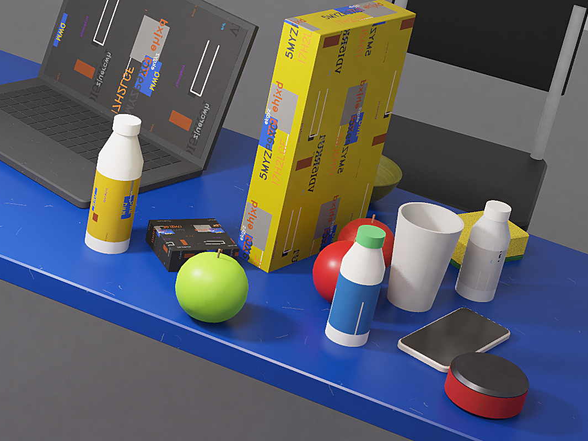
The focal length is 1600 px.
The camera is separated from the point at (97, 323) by 3.46 m.
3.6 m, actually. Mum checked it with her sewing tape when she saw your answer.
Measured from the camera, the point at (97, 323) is 3.6 m away.
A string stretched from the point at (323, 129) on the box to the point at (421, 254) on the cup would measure 0.19 m.
